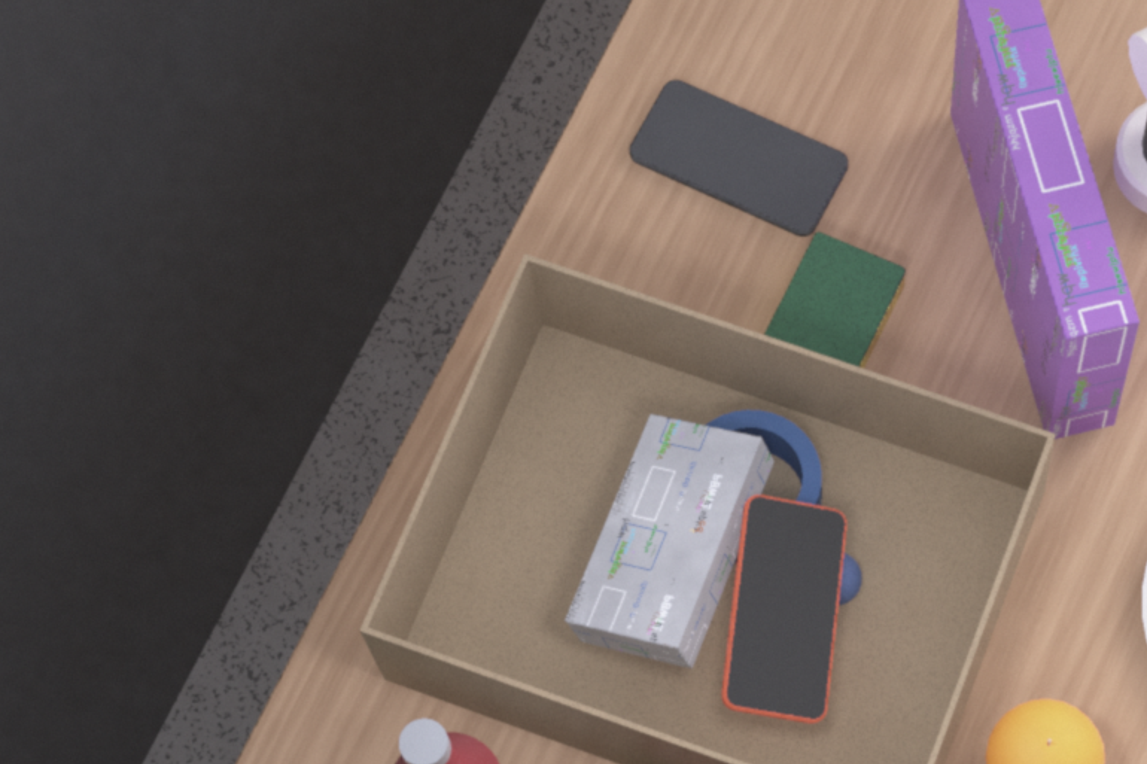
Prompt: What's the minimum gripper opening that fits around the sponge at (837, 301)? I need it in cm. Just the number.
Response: 8

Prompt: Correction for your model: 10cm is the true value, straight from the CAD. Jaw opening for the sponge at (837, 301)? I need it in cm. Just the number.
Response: 10

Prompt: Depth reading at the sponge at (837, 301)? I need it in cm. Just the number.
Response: 291

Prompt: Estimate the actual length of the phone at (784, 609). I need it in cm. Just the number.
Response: 20

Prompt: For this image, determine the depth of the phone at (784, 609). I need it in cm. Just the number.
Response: 274

